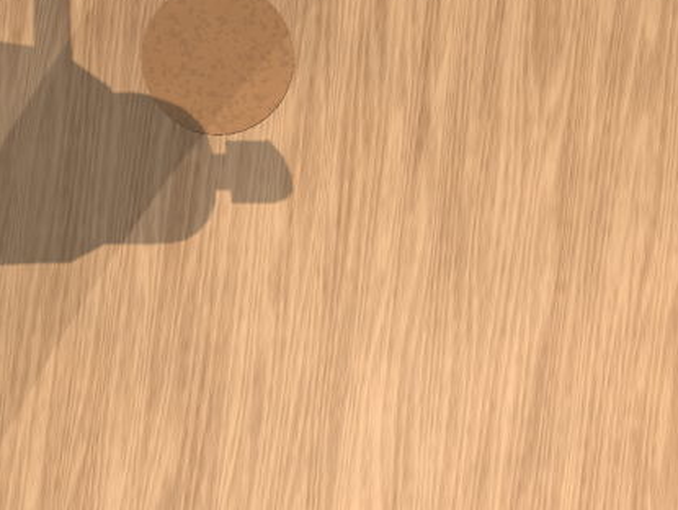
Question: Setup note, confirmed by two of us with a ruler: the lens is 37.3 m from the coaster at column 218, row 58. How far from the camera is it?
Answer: About 37.3 centimeters, going by the photo. Is 37.3 m a typo?

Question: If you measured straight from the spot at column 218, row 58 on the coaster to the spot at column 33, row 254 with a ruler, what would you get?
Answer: 17.2 centimeters

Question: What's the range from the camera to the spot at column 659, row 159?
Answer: 38.9 centimeters

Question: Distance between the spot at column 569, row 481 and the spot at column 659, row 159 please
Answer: 21.3 centimeters

